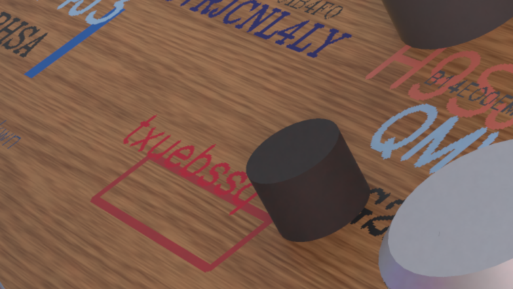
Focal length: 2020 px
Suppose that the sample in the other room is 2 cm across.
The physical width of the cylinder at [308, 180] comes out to 3.5 cm.
